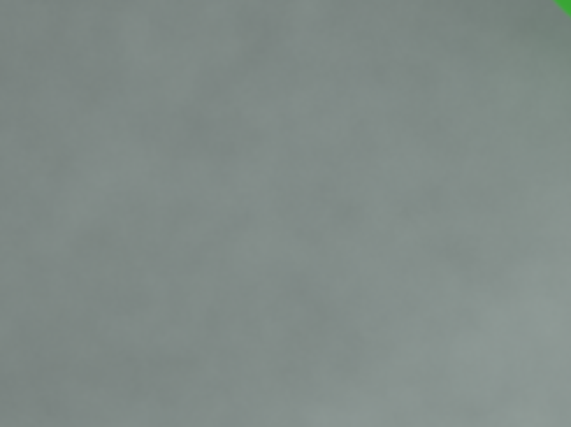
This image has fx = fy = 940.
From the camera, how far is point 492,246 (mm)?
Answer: 226 mm
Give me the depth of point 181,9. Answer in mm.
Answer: 213 mm
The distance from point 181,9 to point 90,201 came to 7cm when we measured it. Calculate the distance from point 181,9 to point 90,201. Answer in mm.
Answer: 70 mm
